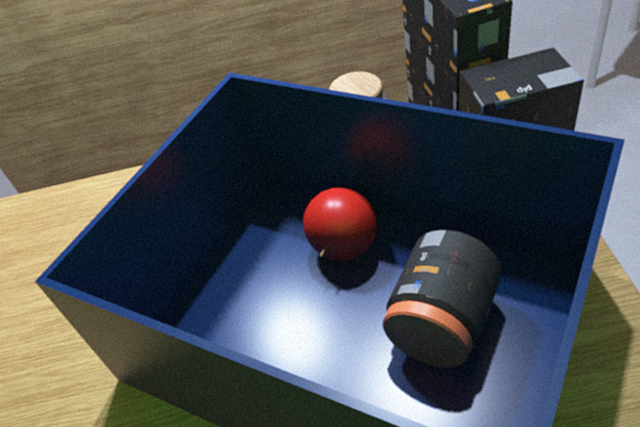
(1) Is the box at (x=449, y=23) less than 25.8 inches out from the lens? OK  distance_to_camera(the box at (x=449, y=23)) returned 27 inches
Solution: no
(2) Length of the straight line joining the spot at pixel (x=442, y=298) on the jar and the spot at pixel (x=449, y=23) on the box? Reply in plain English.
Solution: I get 12.5 inches.
